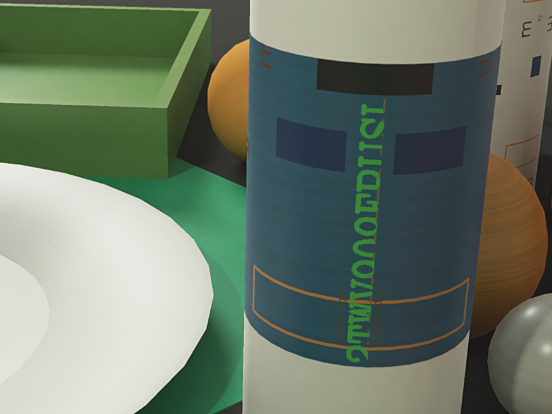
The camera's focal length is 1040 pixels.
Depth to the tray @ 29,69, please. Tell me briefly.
The camera sees the tray @ 29,69 at a depth of 64 centimetres.
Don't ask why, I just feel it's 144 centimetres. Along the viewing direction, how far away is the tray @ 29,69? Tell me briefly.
In camera coordinates, the tray @ 29,69 has a depth of 64 centimetres.
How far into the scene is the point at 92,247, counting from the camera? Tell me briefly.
The z-distance from the camera to the point at 92,247 is 38 centimetres.
